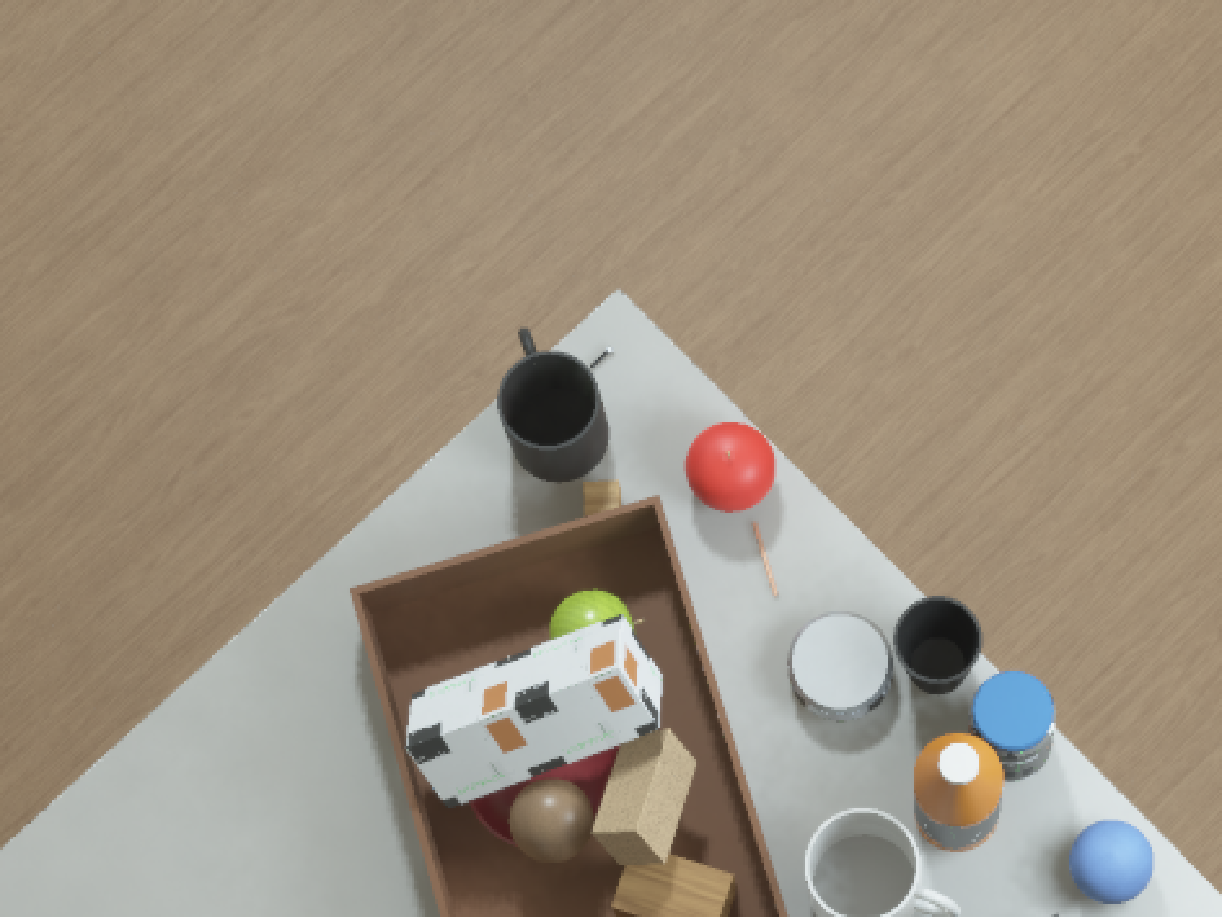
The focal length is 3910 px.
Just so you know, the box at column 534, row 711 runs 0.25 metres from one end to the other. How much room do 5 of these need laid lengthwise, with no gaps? That would be 1.25 metres.
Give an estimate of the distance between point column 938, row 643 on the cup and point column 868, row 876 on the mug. 0.25 metres
